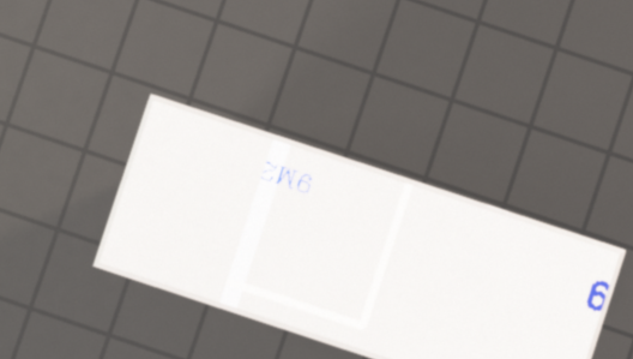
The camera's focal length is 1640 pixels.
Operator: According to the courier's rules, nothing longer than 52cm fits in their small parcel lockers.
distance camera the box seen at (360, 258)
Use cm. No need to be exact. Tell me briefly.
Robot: Roughly 23cm from the viewpoint.
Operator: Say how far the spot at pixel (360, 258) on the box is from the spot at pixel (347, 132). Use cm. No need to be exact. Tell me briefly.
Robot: It comes to 9cm.
